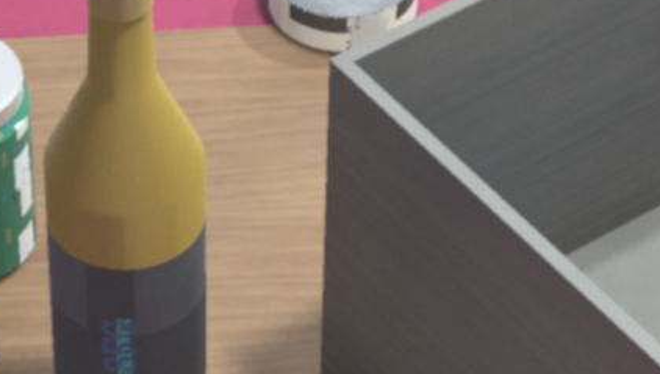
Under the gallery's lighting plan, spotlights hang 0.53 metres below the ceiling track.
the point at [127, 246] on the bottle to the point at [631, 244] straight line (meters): 0.35
